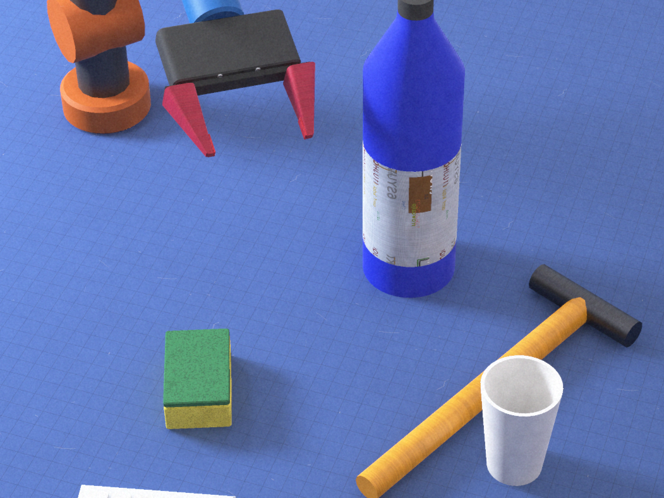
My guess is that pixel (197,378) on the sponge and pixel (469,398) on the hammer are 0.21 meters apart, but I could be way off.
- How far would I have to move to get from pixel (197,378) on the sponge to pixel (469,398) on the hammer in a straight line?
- About 0.24 meters, straight-line.
